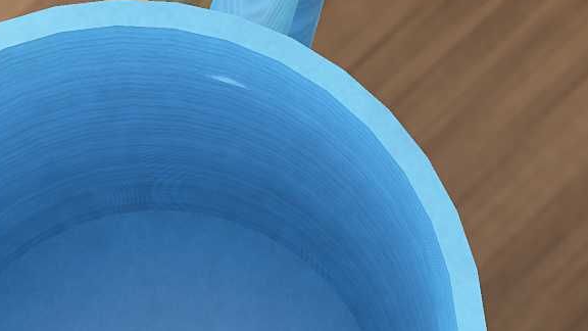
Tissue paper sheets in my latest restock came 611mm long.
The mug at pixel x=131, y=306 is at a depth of 286mm.
